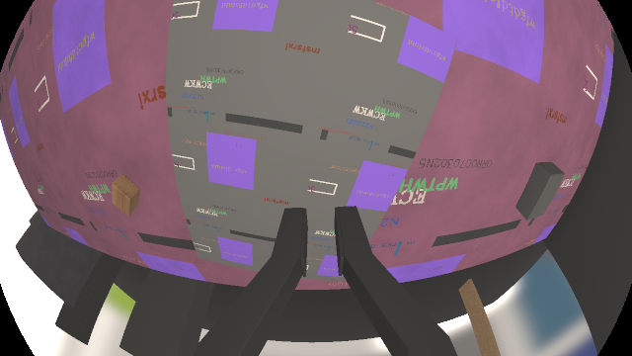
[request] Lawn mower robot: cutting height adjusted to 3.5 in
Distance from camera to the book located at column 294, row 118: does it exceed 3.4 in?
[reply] Yes.
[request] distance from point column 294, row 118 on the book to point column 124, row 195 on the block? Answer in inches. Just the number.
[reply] 6.8
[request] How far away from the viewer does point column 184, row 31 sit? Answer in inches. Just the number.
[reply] 3
